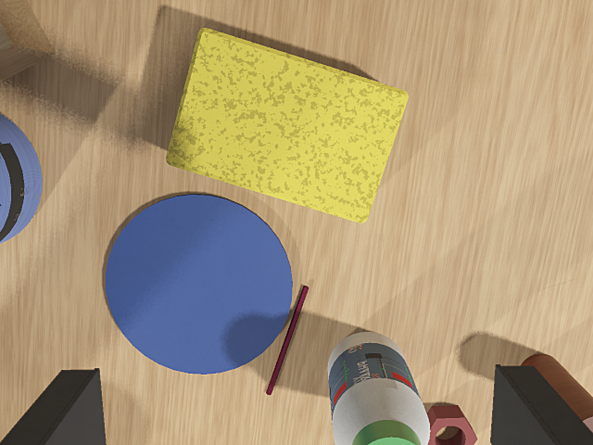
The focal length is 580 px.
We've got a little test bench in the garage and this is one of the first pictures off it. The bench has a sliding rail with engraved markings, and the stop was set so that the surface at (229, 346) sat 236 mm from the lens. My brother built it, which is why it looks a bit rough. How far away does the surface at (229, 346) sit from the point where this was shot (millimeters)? 236 mm
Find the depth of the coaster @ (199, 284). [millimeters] 231 mm
